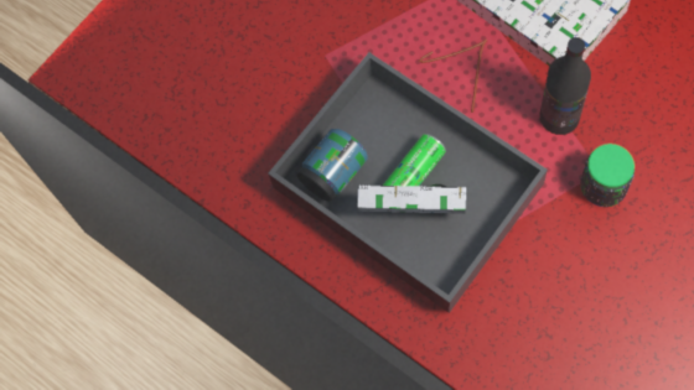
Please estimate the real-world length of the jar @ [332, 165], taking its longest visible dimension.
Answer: roughly 0.12 m
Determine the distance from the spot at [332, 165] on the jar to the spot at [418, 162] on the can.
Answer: roughly 0.16 m
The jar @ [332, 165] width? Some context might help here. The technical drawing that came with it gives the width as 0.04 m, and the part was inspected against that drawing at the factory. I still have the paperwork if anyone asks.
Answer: 0.04 m
